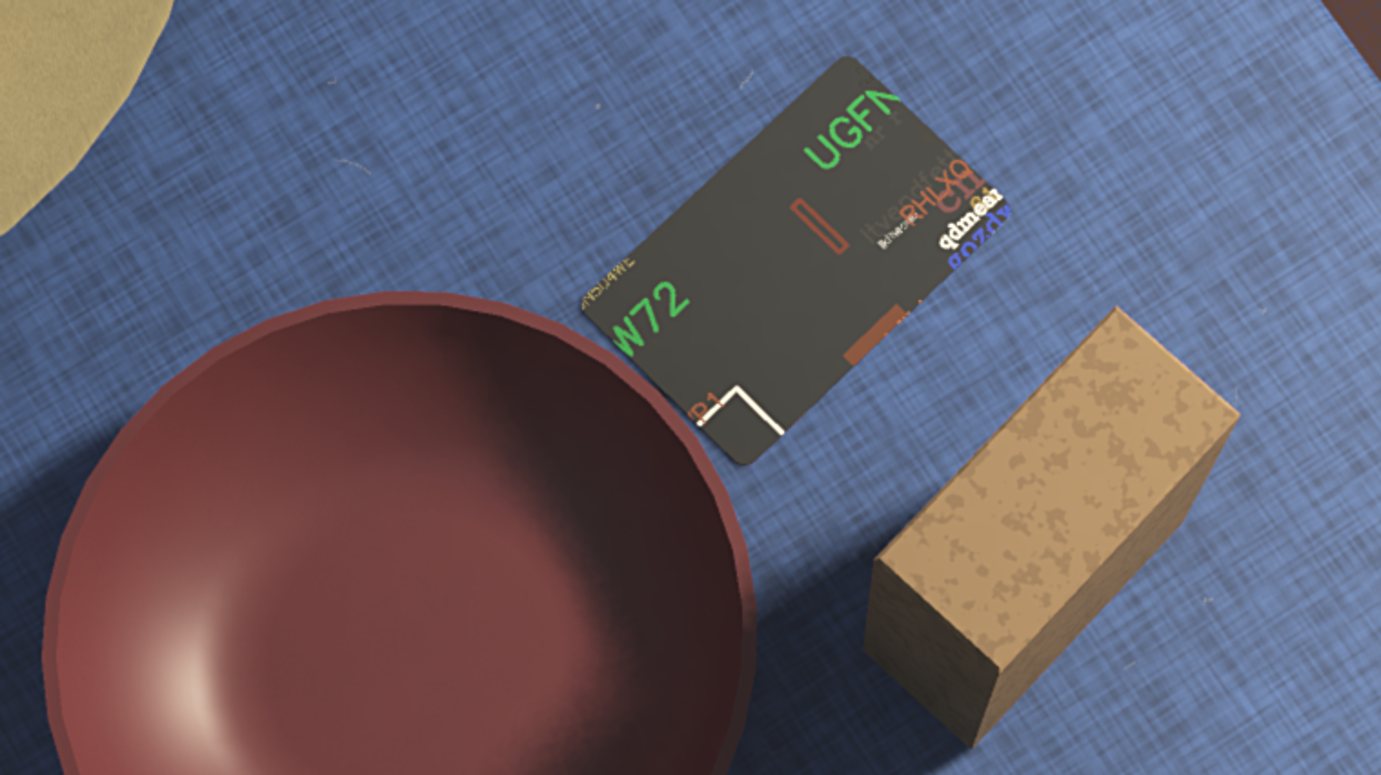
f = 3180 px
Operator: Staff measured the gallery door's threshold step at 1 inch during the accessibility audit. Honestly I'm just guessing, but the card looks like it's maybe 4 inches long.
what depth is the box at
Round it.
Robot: The depth is 24 inches.
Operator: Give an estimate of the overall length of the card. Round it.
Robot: 3 inches or so.
